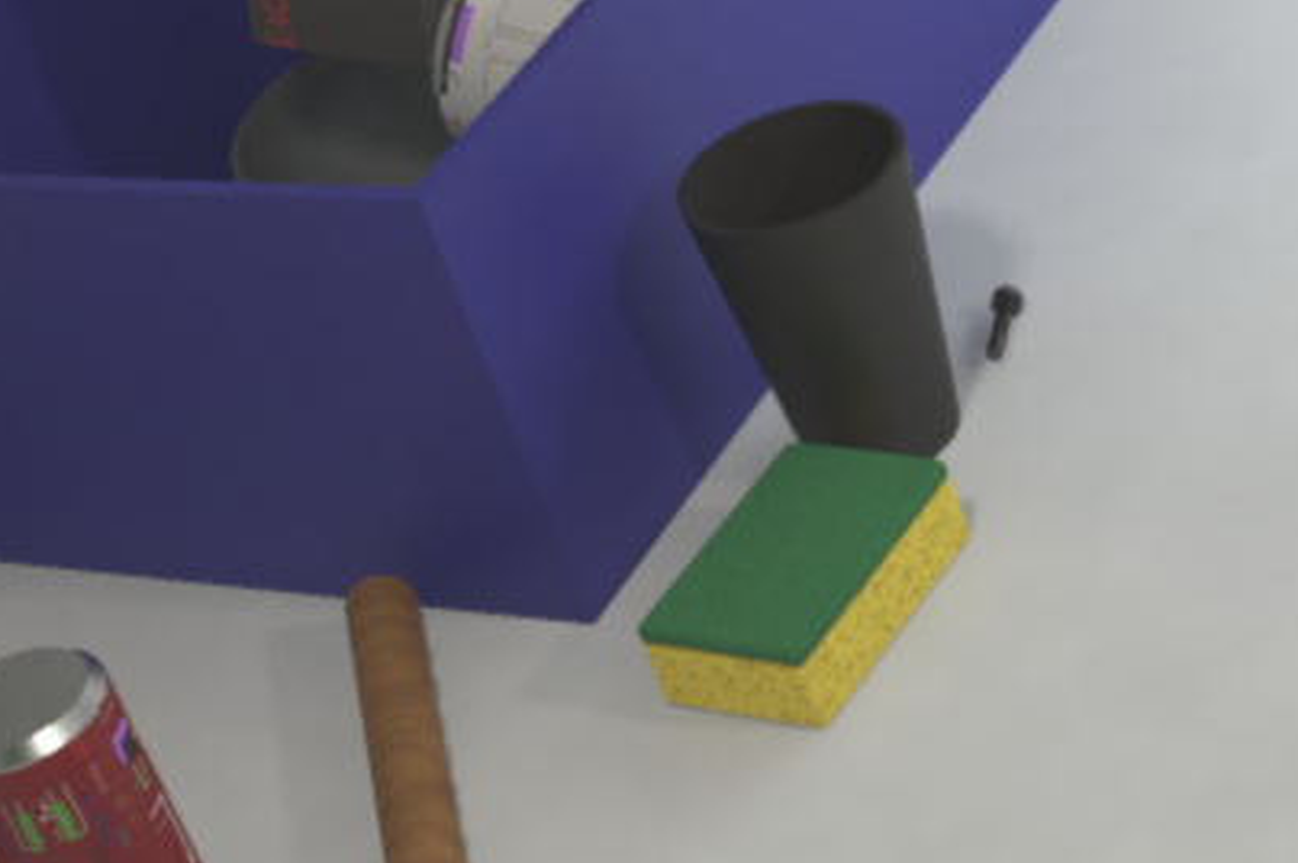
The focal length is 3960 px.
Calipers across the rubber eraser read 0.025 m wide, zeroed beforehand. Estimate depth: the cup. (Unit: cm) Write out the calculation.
Physical span ≈ 6.4 cm
Opposite edges: (732, 308), (927, 268)
Apparent span = √((927 - 732)² + (308 - 268)²) = 199 px
Distance from the camera = focal length · physical span / apparent span = 3960 · 6.4 / 199 = 127.4 cm
